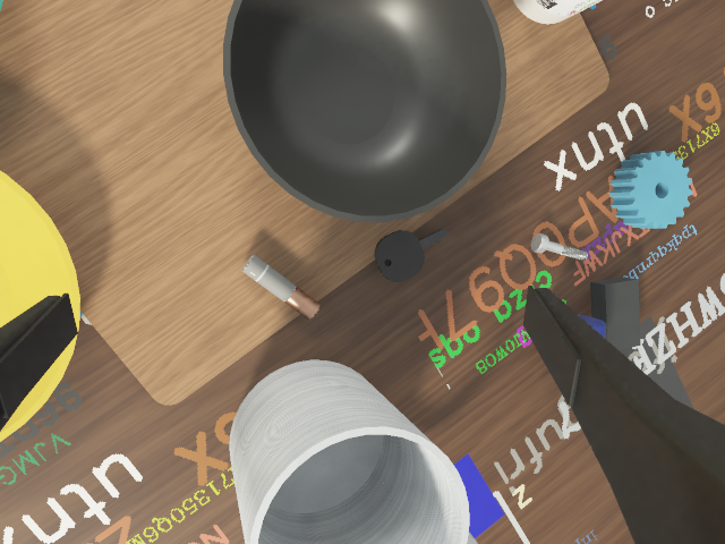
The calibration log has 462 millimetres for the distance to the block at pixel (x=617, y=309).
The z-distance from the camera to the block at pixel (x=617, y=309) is 462 millimetres.
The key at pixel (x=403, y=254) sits 416 millimetres from the camera.
